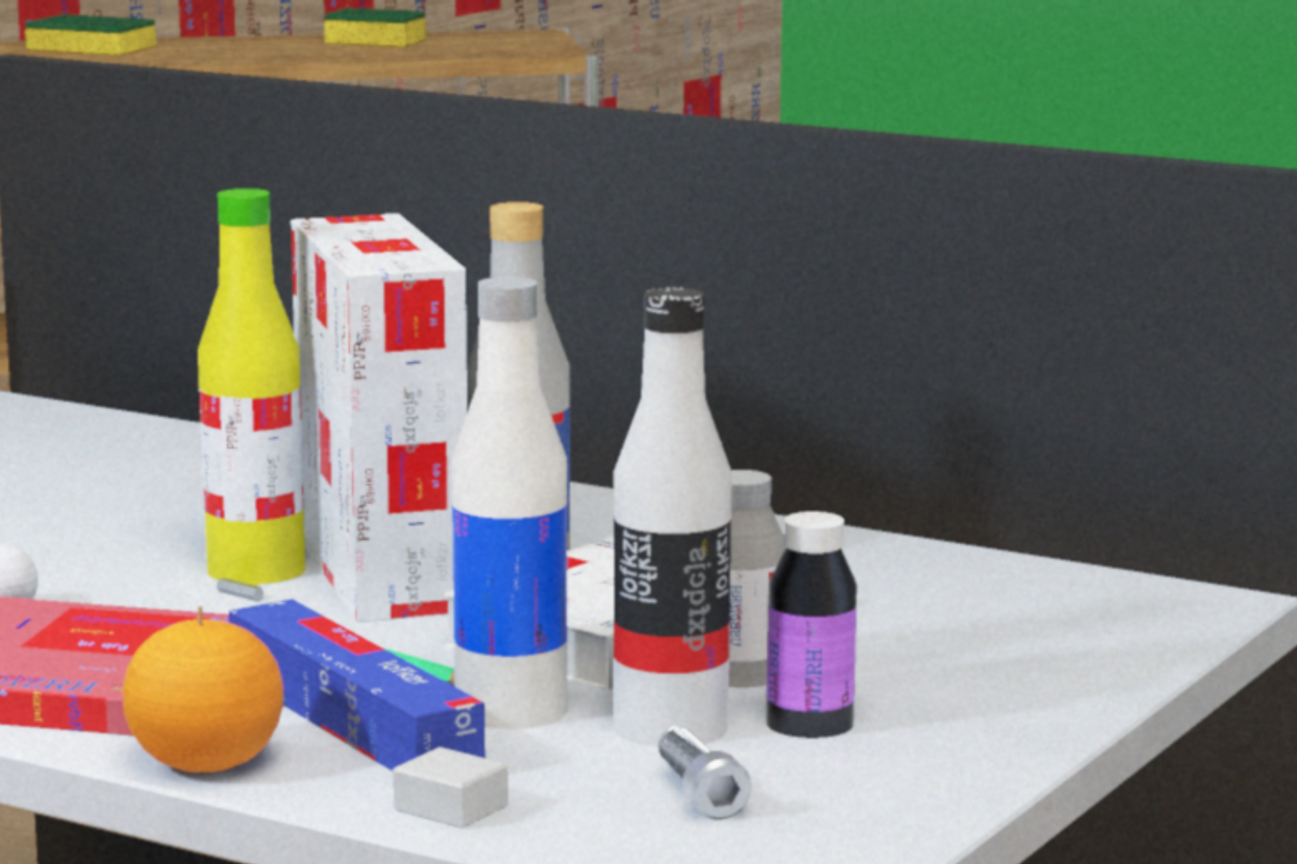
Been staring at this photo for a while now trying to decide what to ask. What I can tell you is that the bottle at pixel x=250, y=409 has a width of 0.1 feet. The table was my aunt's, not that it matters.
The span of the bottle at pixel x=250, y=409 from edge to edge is 0.1 feet.
